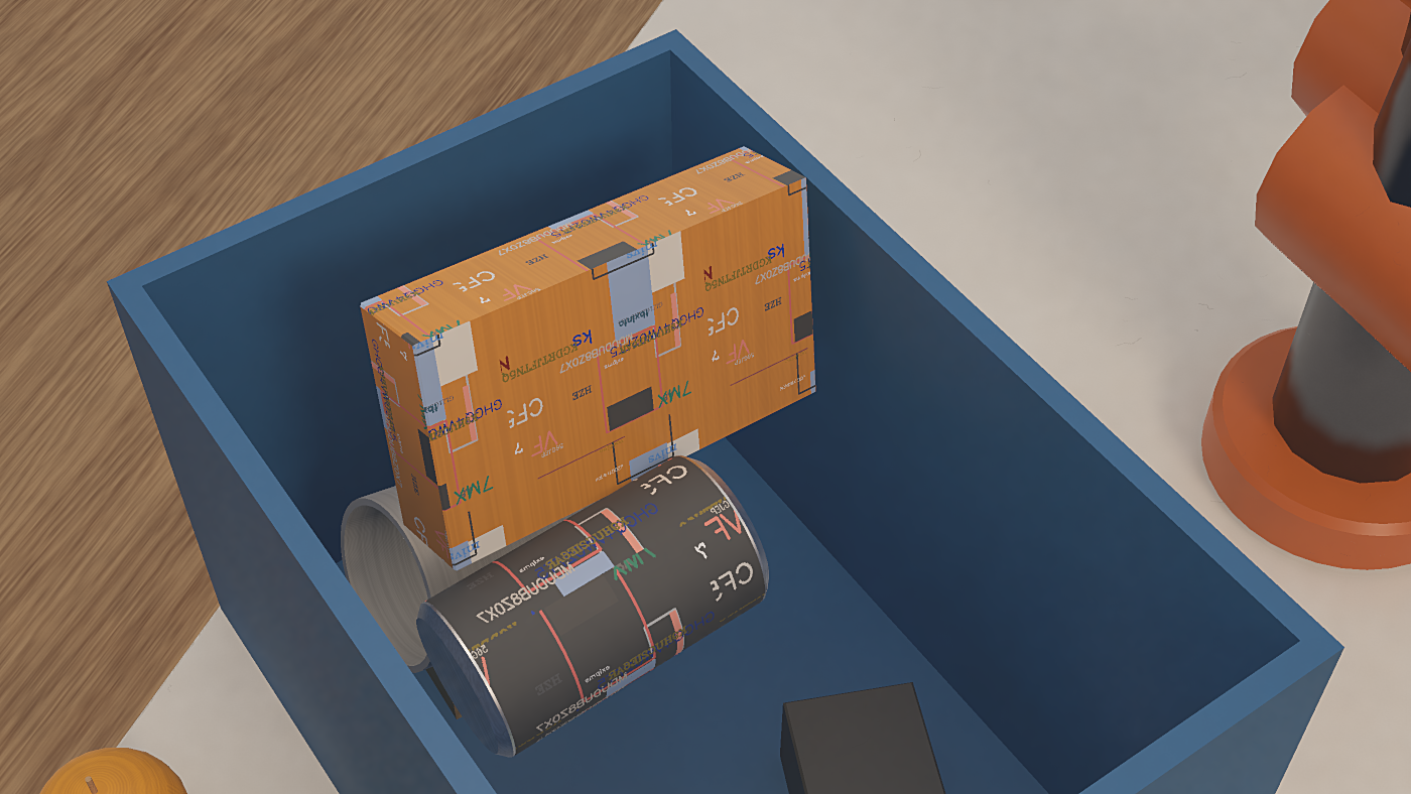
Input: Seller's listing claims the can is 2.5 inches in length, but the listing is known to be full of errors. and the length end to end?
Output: I'd say 5.1 inches.
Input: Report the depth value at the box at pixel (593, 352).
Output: It's about 27.2 inches away.
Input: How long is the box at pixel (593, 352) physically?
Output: It's 7 inches long.
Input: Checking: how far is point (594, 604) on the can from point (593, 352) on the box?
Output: They're about 3.6 inches apart.
